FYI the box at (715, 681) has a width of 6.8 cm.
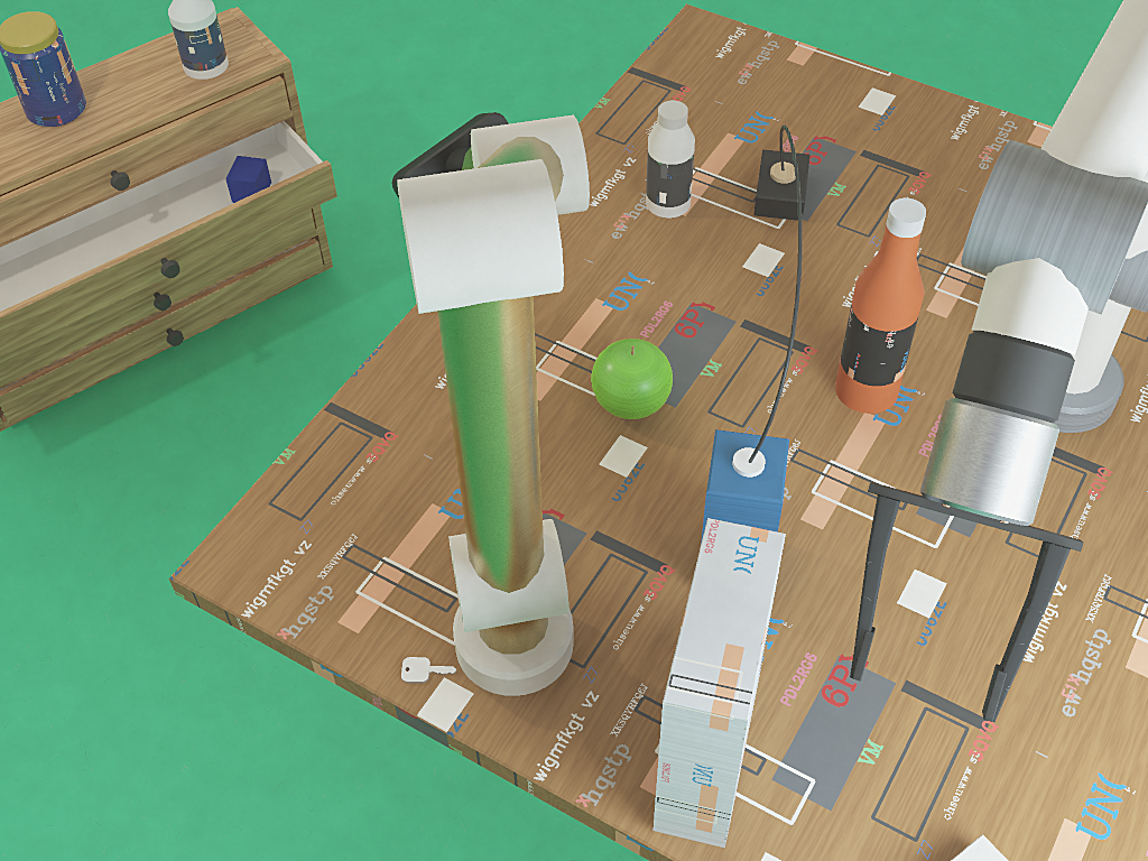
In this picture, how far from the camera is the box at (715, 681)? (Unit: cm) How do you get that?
Physical size = 6.8 cm, as given
Endpoints: (669, 673), (756, 690)
Size in pixels = √((756 - 669)² + (690 - 673)²) = 89 px
Focal length ≈ 1420 px
Distance from the camera = focal length × physical size / size in pixels = 1420 × 6.8 / 89 = 108.5 cm
